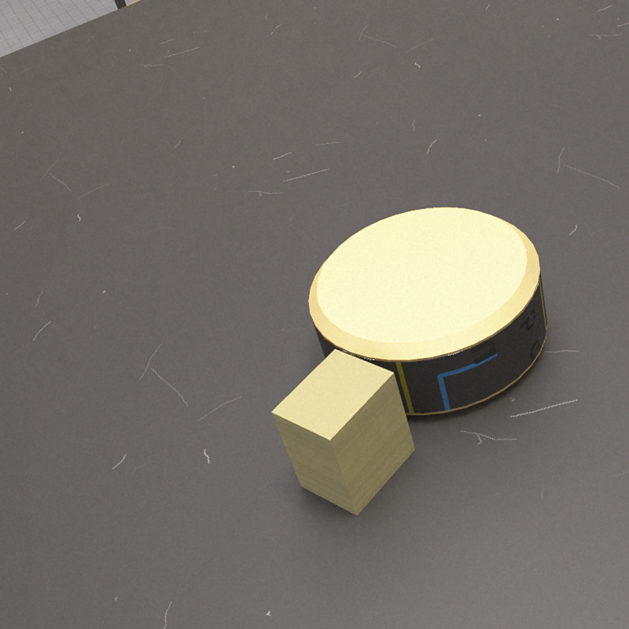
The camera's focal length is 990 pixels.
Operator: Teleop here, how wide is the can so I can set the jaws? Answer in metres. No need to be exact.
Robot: About 0.08 meters across.
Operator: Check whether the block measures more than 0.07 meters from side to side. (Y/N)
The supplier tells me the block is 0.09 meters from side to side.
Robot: Y
